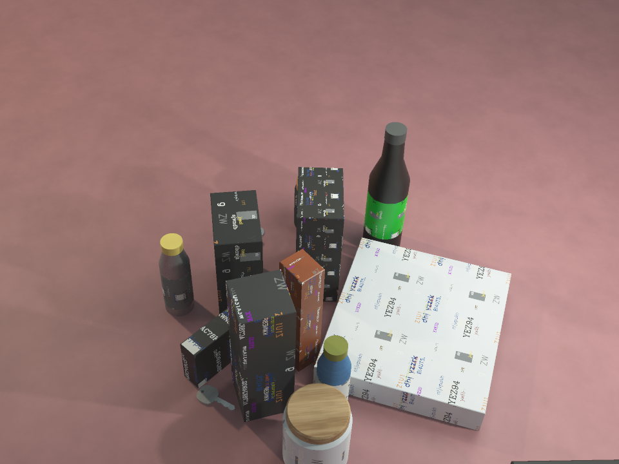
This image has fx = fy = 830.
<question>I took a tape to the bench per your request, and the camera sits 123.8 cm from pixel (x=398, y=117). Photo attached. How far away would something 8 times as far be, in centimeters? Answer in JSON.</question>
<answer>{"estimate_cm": 990.4}</answer>
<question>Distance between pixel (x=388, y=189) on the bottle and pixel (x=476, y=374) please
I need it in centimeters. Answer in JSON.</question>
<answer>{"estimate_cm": 23.1}</answer>
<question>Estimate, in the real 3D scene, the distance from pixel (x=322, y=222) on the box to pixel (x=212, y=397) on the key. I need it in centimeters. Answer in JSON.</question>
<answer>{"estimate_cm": 22.1}</answer>
